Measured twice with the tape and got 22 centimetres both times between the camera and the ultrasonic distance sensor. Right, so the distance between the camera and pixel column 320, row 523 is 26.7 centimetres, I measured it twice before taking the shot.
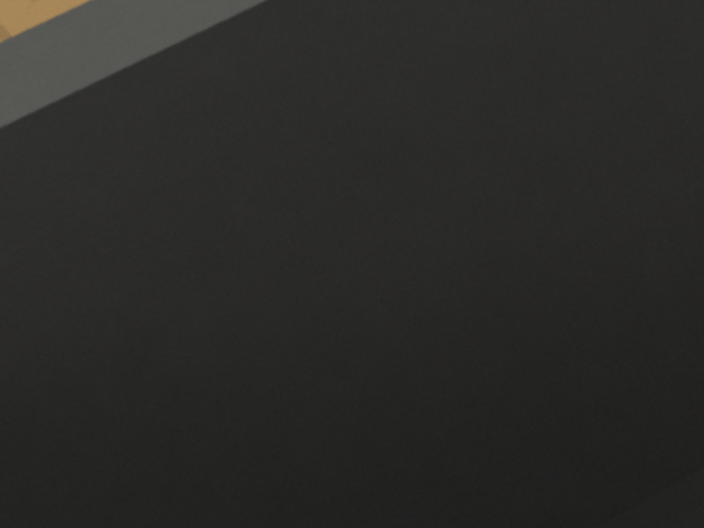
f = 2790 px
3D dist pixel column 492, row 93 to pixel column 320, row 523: 6.6 centimetres.
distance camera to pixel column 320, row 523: 26.7 centimetres.
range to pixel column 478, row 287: 24.3 centimetres.
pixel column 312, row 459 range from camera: 25.3 centimetres.
